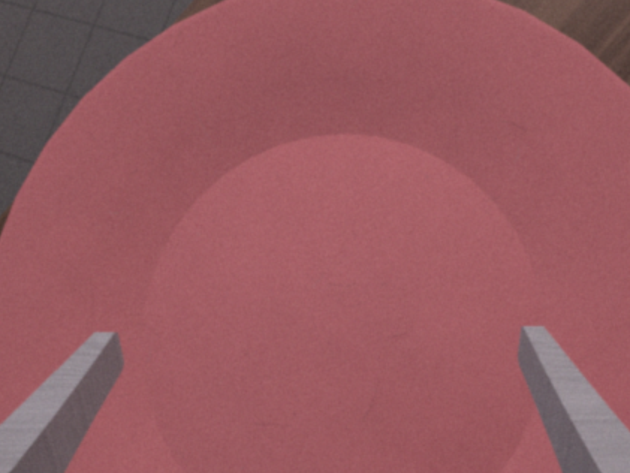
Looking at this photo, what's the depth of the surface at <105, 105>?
about 241 mm
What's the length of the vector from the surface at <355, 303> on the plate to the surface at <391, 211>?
about 37 mm
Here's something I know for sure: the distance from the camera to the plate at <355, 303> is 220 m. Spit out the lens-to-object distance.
Roughly 219 mm. The 220 m figure must have the wrong number or unit.
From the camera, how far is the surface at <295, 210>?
about 231 mm
